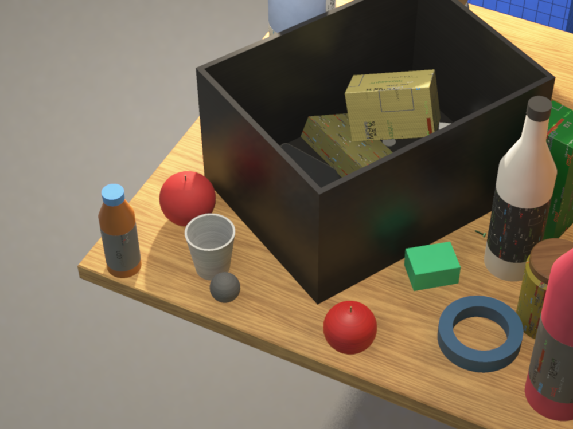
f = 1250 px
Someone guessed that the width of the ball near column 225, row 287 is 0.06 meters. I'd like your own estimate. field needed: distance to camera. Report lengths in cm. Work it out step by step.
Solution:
True span ≈ 4.2 cm
Edge pixels: (209, 287), (240, 287)
Span in the image = 240 - 209 = 31 px
Depth = focal length · true span / span in the image = 1250 · 4.2 / 31 = 169.4 cm
